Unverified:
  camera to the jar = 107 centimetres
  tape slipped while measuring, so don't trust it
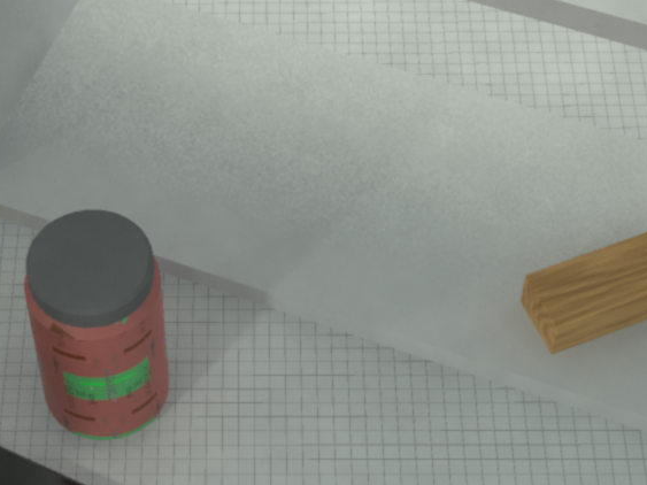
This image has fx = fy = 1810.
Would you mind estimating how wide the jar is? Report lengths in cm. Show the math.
Distance ≈ 88.4 cm
Opposite edges: (34, 337), (162, 312)
Apparent size = √((162 - 34)² + (337 - 312)²) = 130 px
Physical size = distance × apparent size / focal length = 88.4 × 130 / 1810 = 6.3 cm
